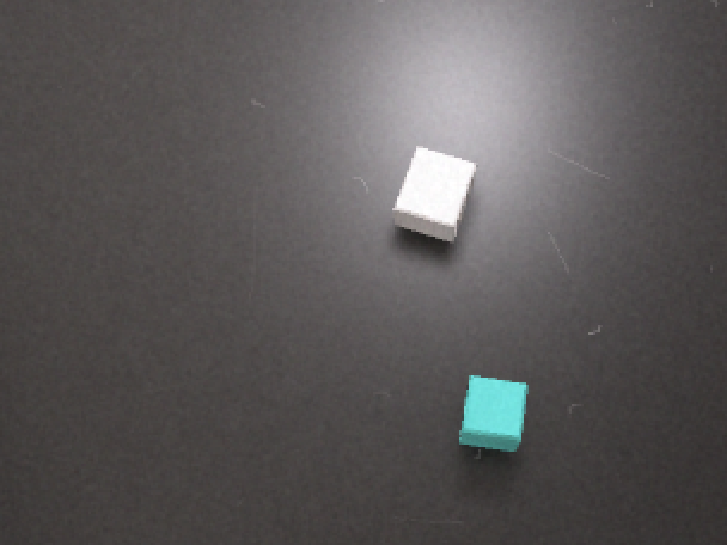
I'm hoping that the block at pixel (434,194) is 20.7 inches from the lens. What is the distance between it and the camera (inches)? ~15.7 inches
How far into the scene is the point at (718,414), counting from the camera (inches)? ~14.4 inches
